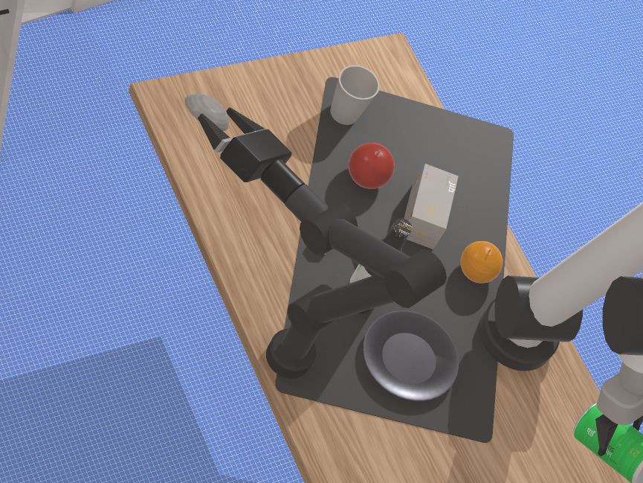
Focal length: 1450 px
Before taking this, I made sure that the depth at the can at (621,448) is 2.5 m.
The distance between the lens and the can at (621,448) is 2.5 m.
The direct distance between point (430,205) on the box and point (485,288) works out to 0.21 m.
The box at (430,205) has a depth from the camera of 3.01 m.
